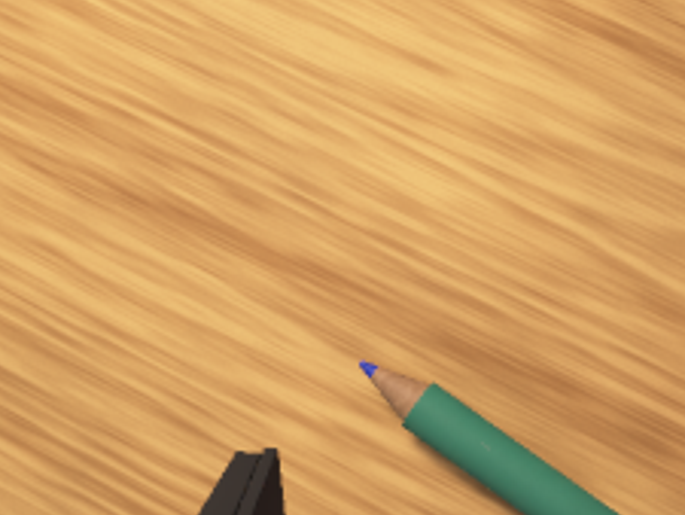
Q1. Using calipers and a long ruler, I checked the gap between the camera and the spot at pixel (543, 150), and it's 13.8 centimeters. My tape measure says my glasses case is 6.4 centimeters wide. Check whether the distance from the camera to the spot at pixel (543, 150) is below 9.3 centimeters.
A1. No

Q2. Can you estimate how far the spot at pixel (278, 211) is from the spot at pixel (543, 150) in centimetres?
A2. 4.8 centimeters

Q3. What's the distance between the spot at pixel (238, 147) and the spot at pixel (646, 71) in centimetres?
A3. 7.4 centimeters

